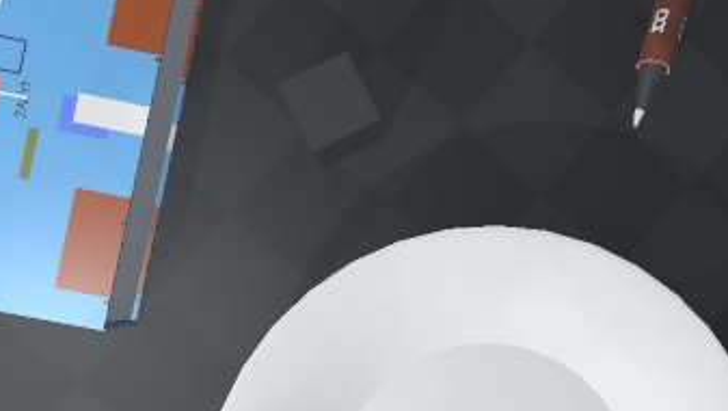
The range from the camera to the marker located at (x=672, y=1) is 20.9 cm.
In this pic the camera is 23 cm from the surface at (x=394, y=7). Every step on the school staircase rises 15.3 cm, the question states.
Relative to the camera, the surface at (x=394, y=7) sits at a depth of 23 cm.
